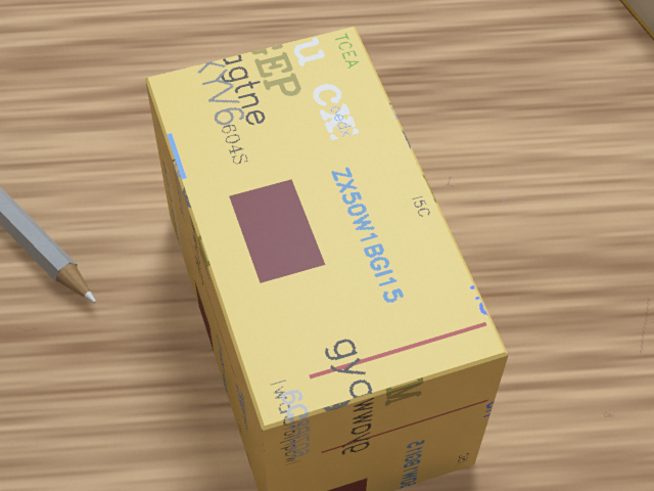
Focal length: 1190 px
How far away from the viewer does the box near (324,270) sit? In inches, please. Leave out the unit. 12.2
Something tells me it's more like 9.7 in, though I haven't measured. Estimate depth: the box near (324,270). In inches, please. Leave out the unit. 12.2
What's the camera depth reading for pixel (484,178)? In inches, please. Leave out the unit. 16.4
